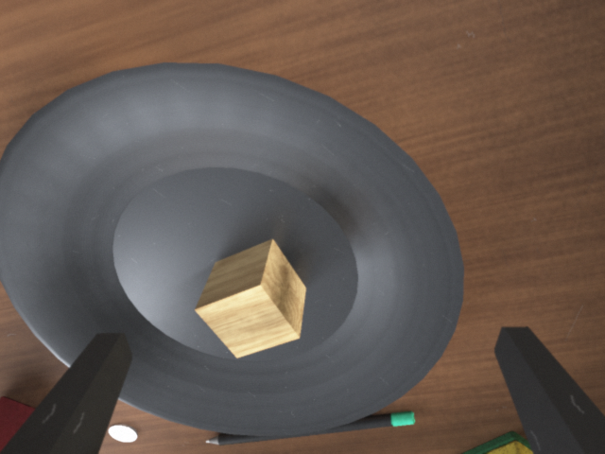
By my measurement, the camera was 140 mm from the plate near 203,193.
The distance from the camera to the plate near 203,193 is 140 mm.
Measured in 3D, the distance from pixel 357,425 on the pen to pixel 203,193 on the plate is 136 mm.
